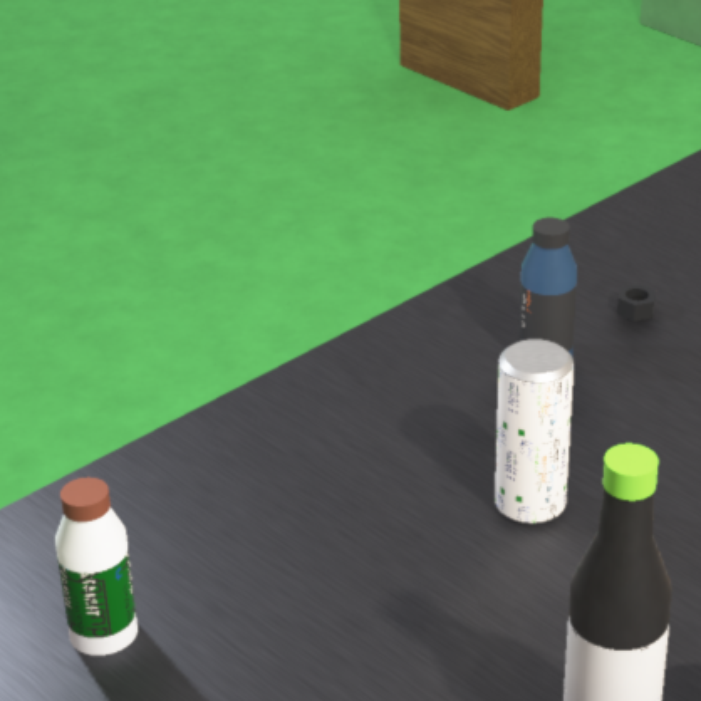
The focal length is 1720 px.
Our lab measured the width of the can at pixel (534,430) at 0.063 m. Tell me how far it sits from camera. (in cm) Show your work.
Physical size ~ 6.3 cm (given)
Opposite edges: (497, 430), (569, 432)
Apparent size = sqrt((569 - 497)**2 + (432 - 430)**2) = 72 px
Distance from the camera = focal length * physical size / apparent size = 1720 * 6.3 / 72 = 150.5 cm
